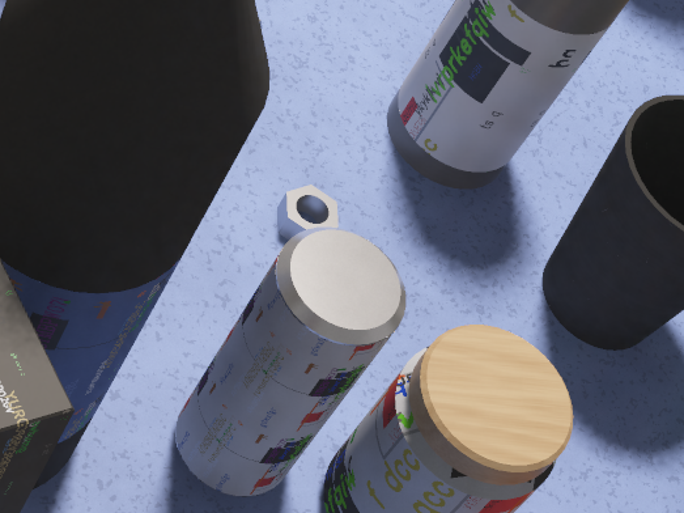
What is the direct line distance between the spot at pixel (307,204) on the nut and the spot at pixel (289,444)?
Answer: 169 mm
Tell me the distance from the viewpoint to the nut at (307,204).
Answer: 881 mm
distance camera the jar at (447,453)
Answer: 714 mm
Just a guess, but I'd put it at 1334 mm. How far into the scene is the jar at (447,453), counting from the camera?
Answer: 714 mm
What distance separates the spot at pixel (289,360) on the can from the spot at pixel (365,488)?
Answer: 87 mm
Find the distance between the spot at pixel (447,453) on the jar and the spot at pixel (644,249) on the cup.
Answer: 176 mm
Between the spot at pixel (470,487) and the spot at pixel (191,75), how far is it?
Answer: 241 mm
